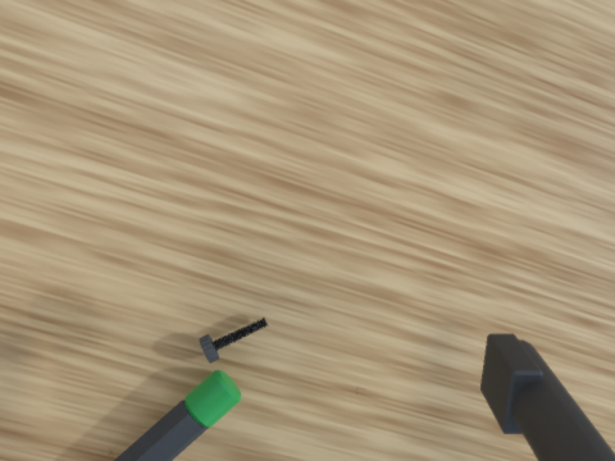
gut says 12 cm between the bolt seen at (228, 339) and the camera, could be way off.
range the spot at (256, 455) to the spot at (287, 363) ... 2.7 cm
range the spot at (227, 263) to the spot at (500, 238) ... 7.7 cm
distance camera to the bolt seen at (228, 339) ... 15.5 cm
